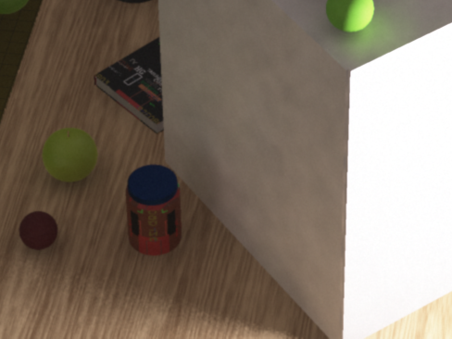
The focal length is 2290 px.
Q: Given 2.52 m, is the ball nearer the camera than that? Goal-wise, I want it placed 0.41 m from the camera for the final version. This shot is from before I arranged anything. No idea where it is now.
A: No.
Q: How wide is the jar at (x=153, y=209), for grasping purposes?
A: 0.08 m.
